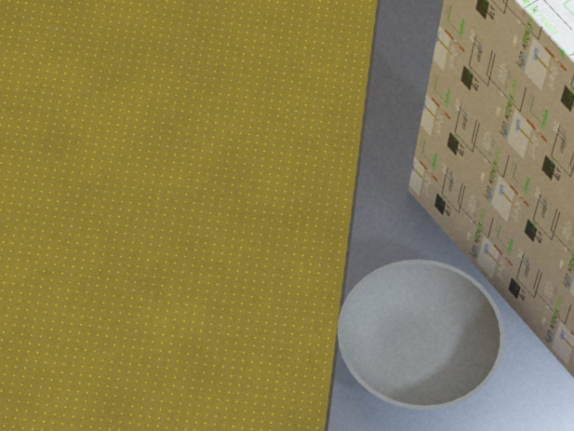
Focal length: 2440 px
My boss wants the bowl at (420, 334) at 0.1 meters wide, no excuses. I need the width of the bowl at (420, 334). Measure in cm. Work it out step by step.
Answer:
Depth ≈ 162.0 cm
Edges: (338, 334), (504, 334)
Span in pixels = 504 − 338 = 166 px
True span = depth × span in pixels ÷ focal length = 162.0 × 166 ÷ 2440 = 11.0 cm
